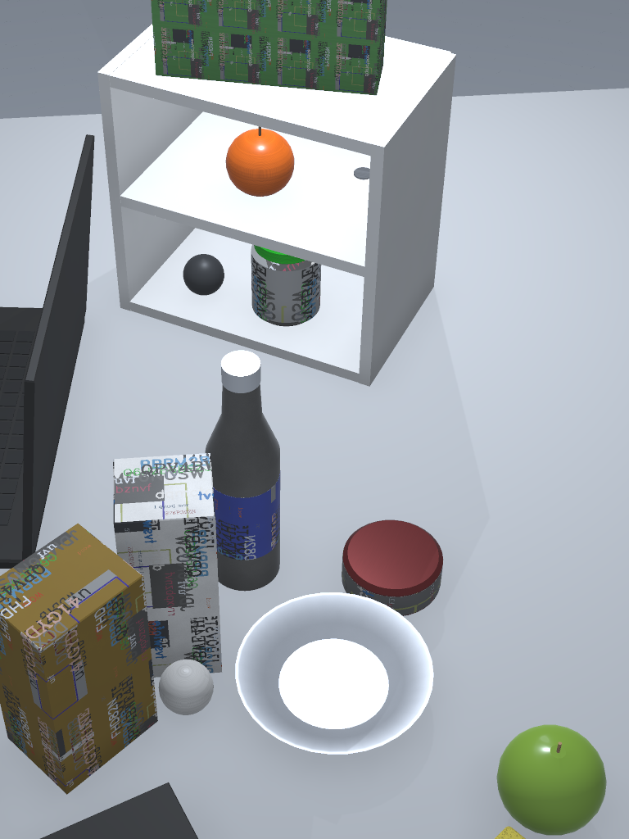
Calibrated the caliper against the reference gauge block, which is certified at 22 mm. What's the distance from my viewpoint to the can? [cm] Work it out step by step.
Physical size ~ 8.6 cm
Endpoints: (345, 544), (440, 583)
Apparent size = sqrt((440 - 345)**2 + (583 - 544)**2) = 103 px
Focal length ~ 1420 px
Depth = focal length * physical size / apparent size = 1420 * 8.6 / 103 = 118.6 cm
